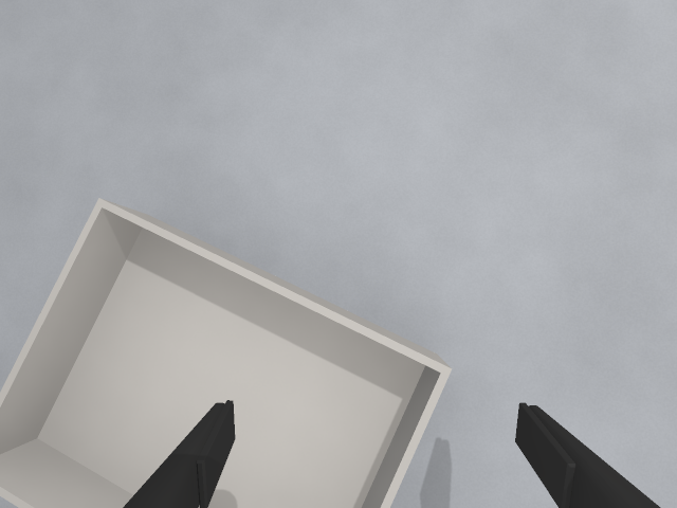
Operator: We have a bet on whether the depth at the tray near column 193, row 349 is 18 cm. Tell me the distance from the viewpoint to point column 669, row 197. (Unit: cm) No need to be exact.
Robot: about 14 cm
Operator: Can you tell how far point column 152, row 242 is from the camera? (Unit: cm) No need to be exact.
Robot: about 16 cm
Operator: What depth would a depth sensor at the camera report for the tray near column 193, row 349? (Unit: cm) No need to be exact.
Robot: about 15 cm
